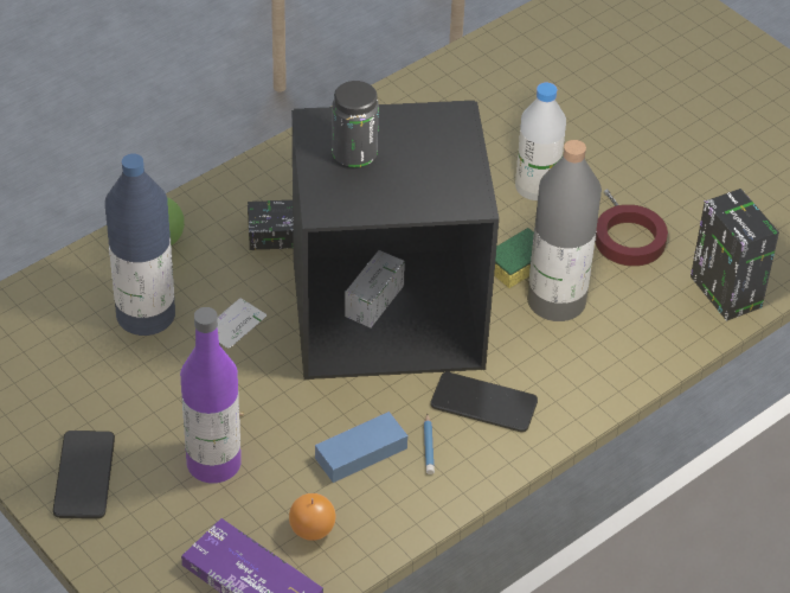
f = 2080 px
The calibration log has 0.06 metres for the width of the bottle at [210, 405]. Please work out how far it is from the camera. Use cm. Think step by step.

Physical size ≈ 6.0 cm (given)
Opposite edges: (181, 396), (236, 394)
Apparent size = √((236 − 181)² + (396 − 394)²) = 55 px
Depth = focal length × physical size ÷ apparent size = 2080 × 6.0 ÷ 55 = 226.9 cm
